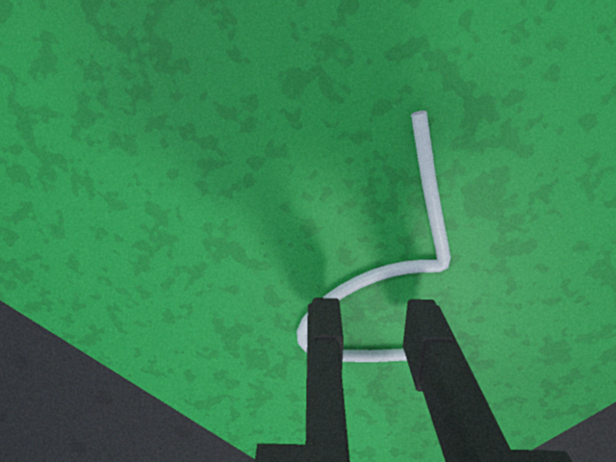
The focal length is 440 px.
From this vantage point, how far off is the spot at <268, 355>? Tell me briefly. Looks like 18.9 centimeters.
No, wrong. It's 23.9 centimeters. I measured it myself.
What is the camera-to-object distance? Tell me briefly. Depth: 23.9 centimeters.
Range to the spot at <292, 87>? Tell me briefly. Depth: 17.8 centimeters.
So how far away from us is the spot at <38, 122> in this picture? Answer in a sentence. The depth is 18.7 centimeters.
